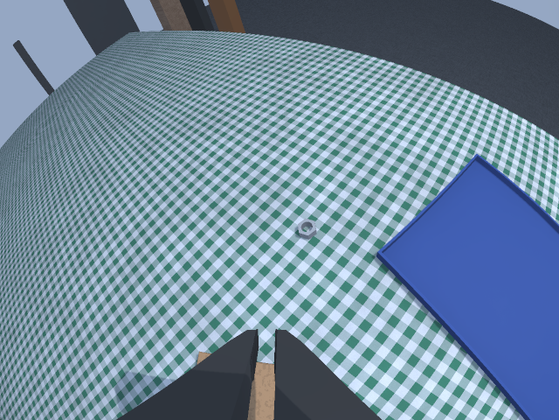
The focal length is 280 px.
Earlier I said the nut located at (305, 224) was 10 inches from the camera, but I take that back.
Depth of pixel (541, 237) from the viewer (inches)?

7.5 inches

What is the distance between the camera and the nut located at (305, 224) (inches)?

10.2 inches

